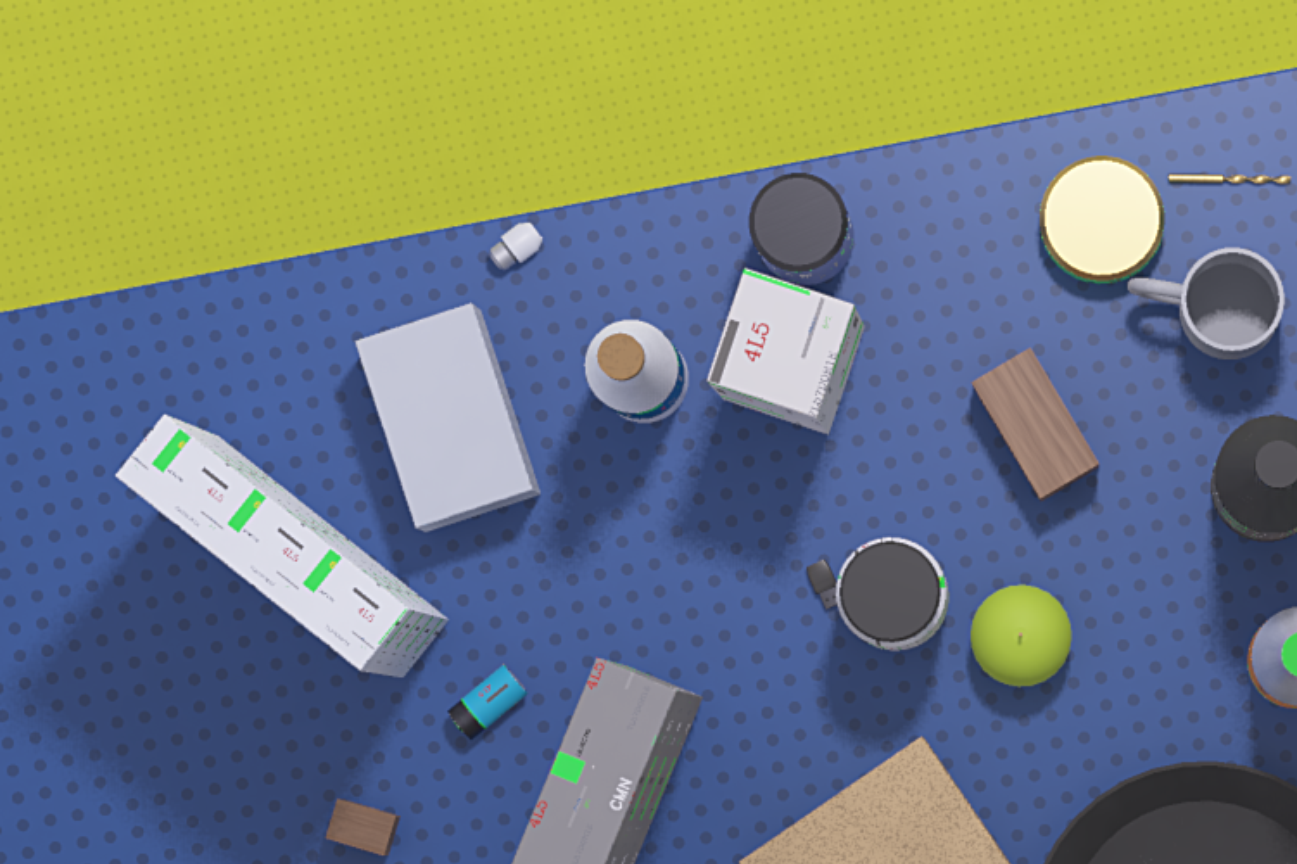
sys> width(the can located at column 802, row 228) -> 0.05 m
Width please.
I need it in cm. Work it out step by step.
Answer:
Real size ≈ 5.0 cm (your figure)
There's nothing to calculate: the width is 5.0 cm.
